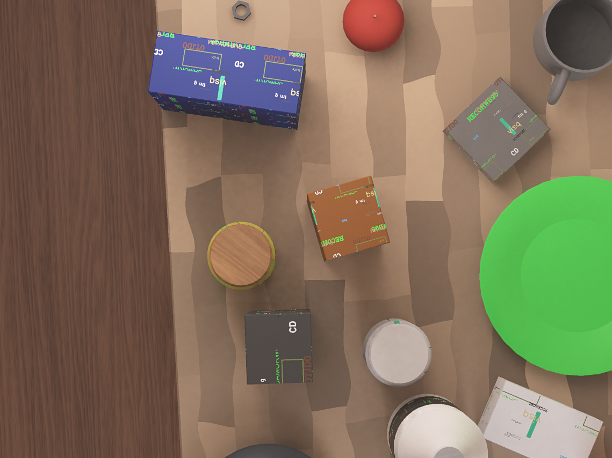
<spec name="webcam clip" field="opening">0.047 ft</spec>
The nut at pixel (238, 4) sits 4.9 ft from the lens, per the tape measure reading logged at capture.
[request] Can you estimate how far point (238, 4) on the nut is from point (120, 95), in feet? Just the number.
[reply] 1.6
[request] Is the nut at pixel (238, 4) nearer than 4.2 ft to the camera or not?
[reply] No.
